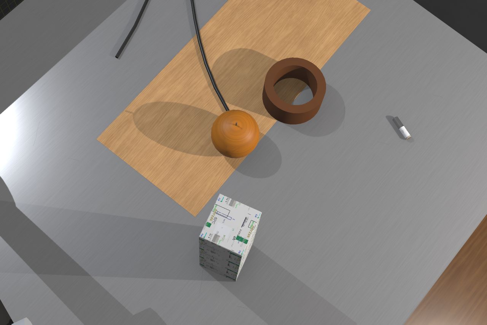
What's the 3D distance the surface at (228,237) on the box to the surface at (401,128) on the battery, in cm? About 43.5 cm.
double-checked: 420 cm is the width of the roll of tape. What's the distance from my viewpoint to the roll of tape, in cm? About 121.3 cm.
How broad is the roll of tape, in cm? 420 cm can't be right. It looks like about 10.4 cm.
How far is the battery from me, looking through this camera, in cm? About 120.2 cm.
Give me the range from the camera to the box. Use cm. About 93 cm.
